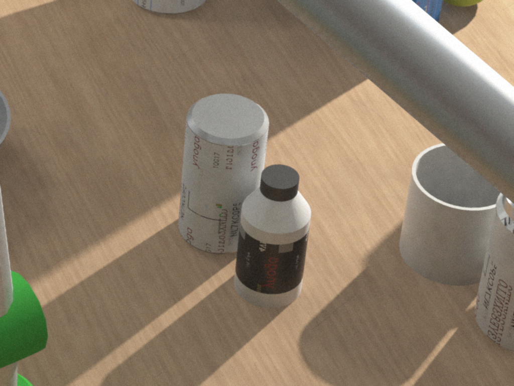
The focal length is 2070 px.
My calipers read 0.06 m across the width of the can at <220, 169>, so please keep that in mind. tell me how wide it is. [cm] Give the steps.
True size ~ 6.0 cm (as stated)
There's nothing to calculate: the width is 6.0 cm.
